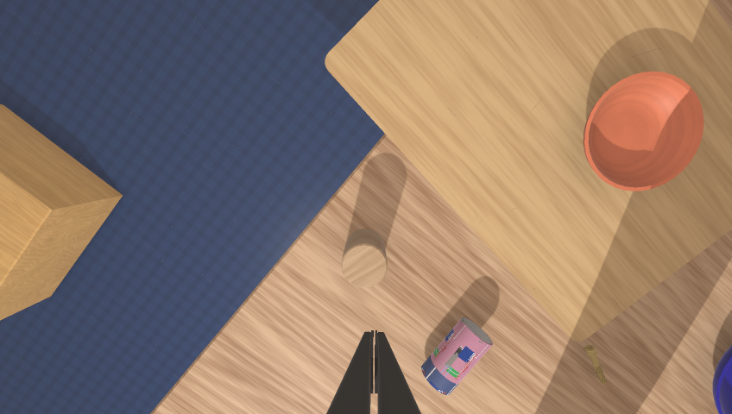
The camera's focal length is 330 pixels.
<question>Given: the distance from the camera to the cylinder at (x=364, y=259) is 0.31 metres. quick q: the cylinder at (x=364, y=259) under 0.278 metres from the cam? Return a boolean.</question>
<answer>False</answer>
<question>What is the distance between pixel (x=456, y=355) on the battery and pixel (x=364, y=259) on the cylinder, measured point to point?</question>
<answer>It comes to 0.15 metres.</answer>
